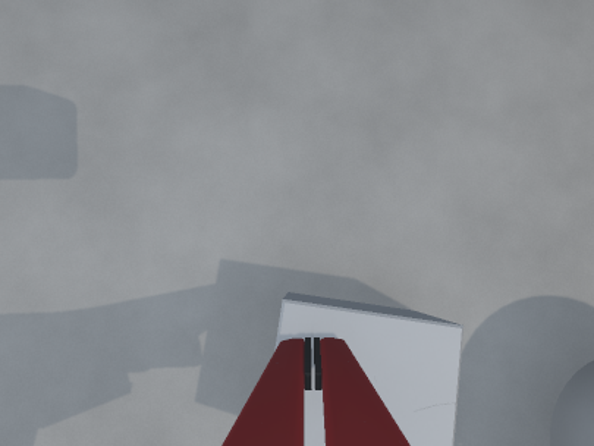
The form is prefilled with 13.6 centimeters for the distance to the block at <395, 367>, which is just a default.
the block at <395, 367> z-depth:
12 centimeters
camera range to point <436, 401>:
11.9 centimeters
